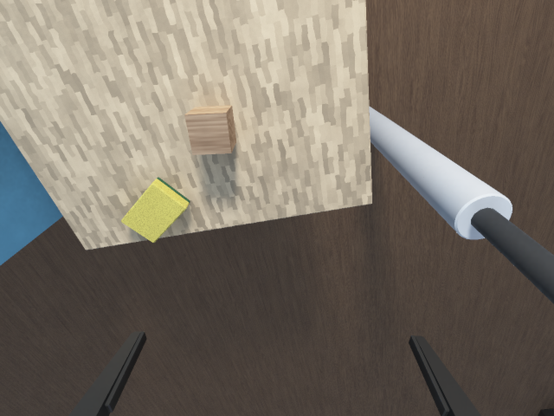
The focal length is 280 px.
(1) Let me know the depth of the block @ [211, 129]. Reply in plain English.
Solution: Roughly 36.6 cm.
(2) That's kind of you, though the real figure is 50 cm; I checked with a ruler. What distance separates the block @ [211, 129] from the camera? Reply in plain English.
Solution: According to the information above, 50 cm.
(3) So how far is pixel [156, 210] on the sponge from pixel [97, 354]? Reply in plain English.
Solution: 280.2 cm
